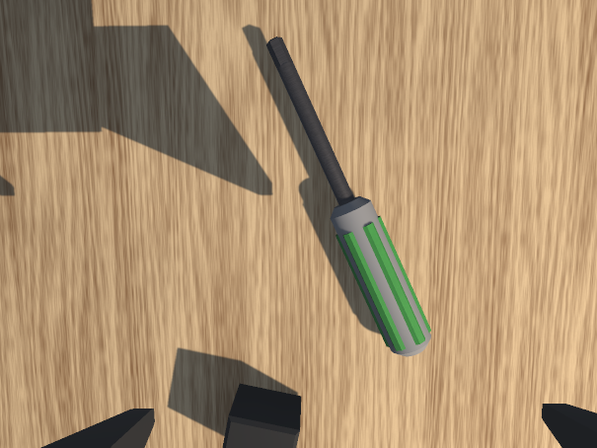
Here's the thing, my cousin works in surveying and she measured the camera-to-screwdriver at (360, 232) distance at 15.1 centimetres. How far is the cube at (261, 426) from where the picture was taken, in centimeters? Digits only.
15.1
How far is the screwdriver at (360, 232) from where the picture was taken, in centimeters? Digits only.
15.1
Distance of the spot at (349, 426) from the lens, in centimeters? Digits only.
17.8
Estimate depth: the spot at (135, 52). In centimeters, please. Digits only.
16.3
